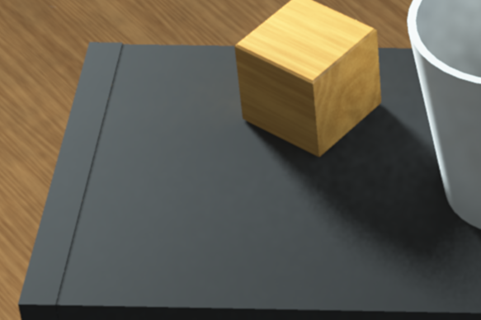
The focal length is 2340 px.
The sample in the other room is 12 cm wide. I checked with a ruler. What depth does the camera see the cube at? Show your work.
Physical size ≈ 6.4 cm
Edge pixels: (242, 40), (375, 107)
Apparent size = √((375 - 242)² + (107 - 40)²) = 149 px
Distance = focal length × physical size / apparent size = 2340 × 6.4 / 149 = 100.5 cm
